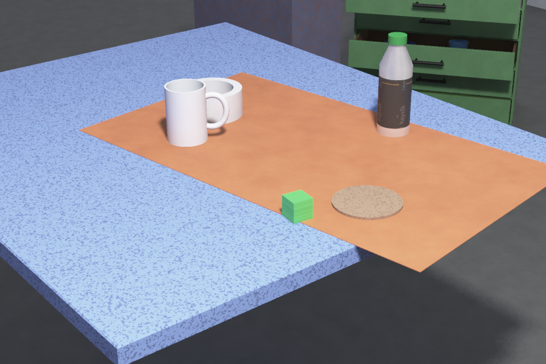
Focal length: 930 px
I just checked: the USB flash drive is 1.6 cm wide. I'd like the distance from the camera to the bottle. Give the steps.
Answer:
True span ≈ 17.1 cm
Endpoints: (392, 136), (397, 31)
Span in the image = √((397 − 392)² + (136 − 31)²) = 105 px
Distance = focal length × true span / span in the image = 930 × 17.1 / 105 = 151.5 cm
